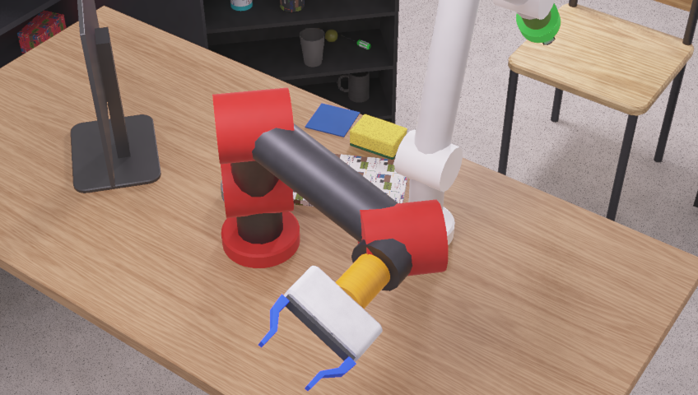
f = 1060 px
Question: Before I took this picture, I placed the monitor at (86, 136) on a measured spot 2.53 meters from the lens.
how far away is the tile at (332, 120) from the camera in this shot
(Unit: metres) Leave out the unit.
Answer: 2.59

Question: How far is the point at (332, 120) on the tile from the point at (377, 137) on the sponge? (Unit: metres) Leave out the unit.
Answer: 0.16

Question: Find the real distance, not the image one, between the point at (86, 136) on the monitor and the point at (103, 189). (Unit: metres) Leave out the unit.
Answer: 0.2

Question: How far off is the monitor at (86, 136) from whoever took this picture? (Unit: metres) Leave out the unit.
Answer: 2.53

